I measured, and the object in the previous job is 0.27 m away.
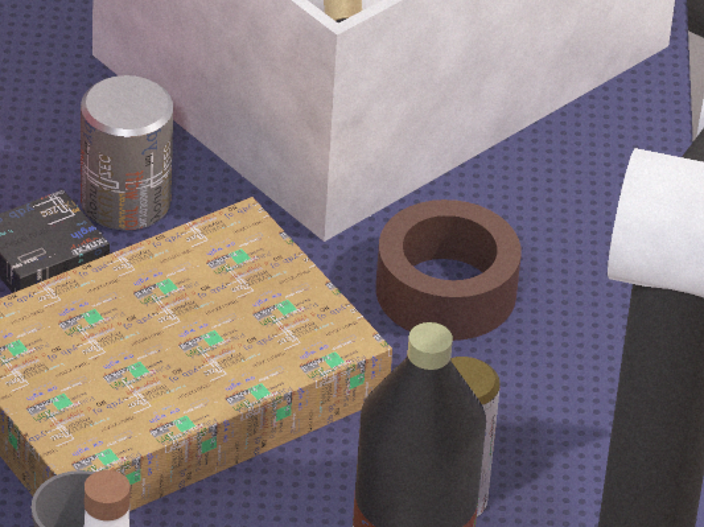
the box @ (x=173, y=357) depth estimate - 3.01 m
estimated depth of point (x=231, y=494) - 2.99 m
